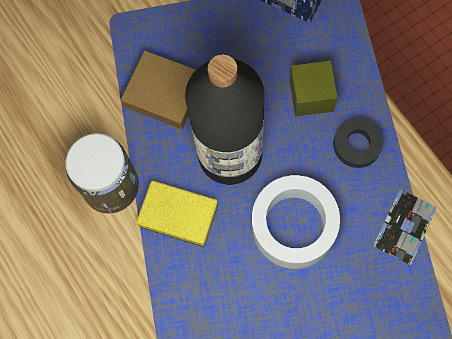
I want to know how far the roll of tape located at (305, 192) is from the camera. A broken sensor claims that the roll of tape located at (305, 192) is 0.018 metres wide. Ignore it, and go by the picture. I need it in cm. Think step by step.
Real size ≈ 11.1 cm
Opposite edges: (252, 221), (339, 221)
Apparent size = 339 − 252 = 87 px
Focal length ≈ 840 px
Distance from the camera = focal length × real size / apparent size = 840 × 11.1 / 87 = 107.2 cm
